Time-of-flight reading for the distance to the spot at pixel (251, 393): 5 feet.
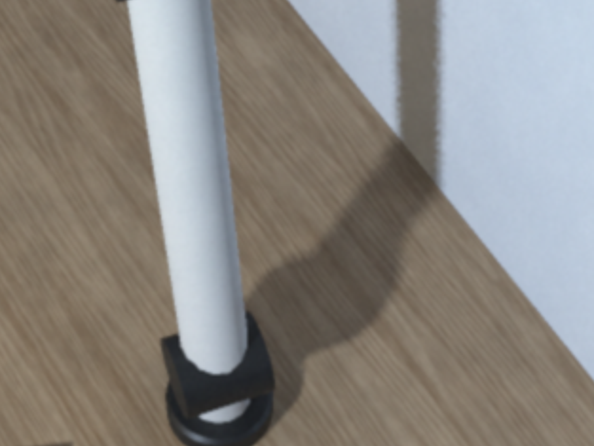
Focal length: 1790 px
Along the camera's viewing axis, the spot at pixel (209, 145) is 4 feet out.
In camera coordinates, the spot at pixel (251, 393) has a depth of 5 feet.
